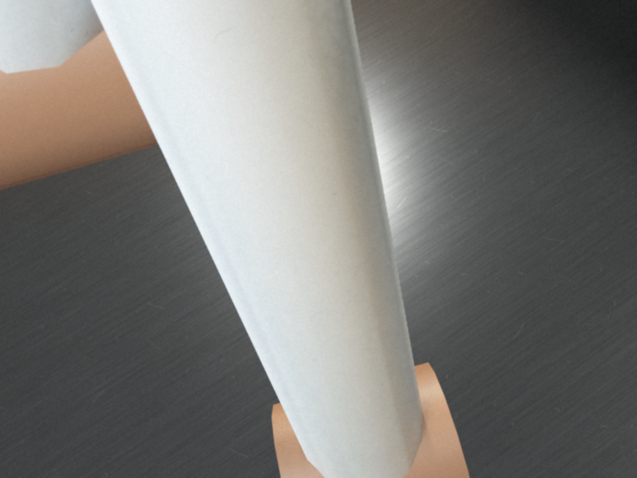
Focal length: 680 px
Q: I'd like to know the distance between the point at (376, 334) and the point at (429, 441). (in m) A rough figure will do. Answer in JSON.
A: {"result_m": 0.14}
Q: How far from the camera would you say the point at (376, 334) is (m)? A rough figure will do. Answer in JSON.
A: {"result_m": 0.3}
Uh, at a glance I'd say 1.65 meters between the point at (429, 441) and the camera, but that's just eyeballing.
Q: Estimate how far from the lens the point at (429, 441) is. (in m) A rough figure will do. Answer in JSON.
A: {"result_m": 0.41}
